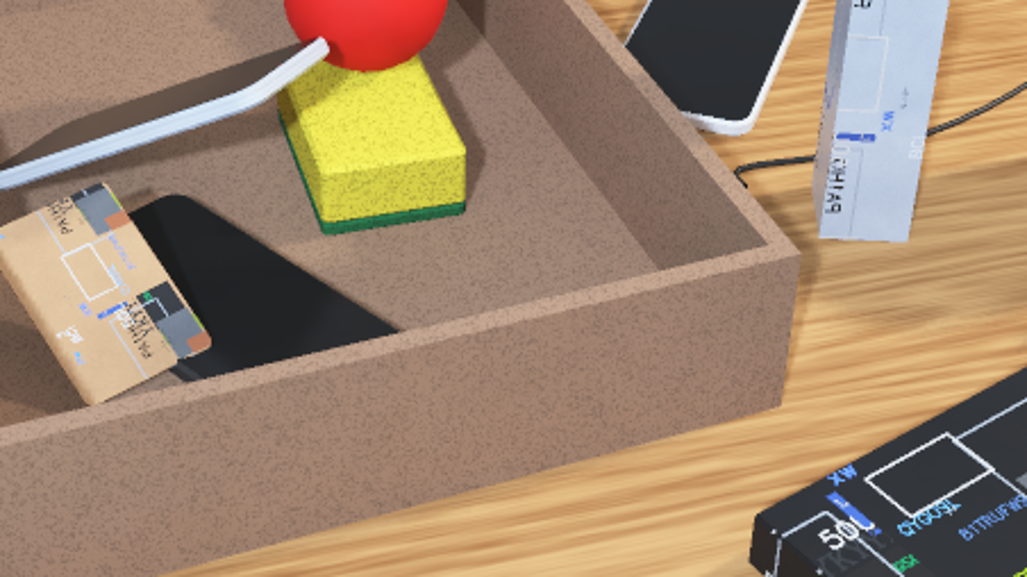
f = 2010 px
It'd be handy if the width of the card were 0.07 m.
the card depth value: 0.78 m
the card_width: 0.05 m
